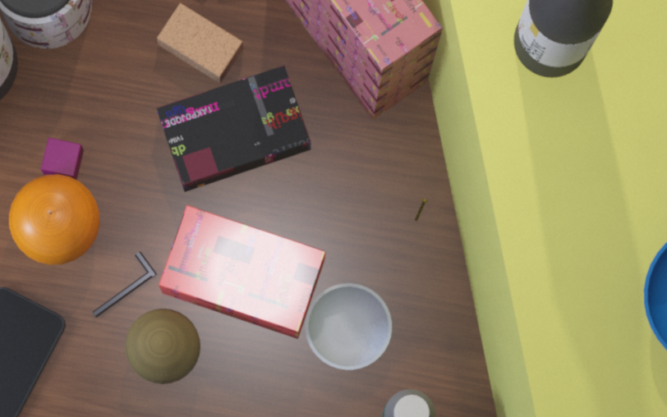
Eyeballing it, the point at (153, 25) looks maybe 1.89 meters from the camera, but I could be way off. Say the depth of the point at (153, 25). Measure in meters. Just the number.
2.11
